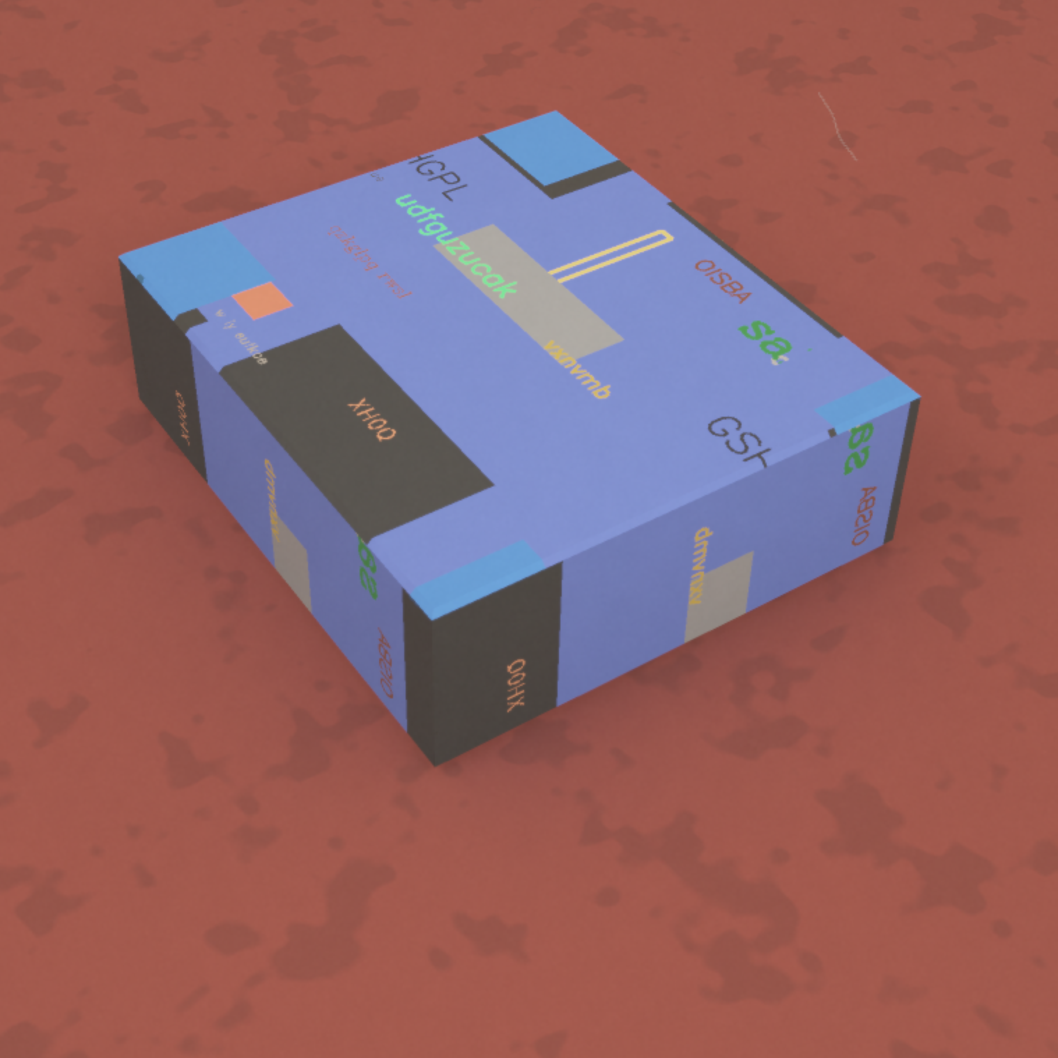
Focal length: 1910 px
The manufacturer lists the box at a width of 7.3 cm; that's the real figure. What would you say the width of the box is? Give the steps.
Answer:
True span = 7.3 cm (given)
No estimate is needed, so the answer is 7.3 cm.
